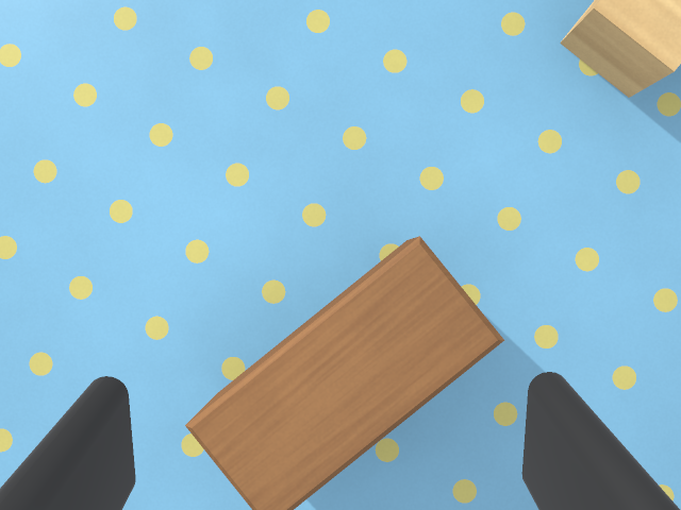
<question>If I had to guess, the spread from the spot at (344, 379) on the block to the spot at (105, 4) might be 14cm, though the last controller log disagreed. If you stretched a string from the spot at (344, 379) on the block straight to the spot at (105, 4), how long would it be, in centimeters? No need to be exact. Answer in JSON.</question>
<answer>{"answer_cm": 13}</answer>
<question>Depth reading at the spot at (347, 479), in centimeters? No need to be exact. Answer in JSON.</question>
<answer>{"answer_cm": 18}</answer>
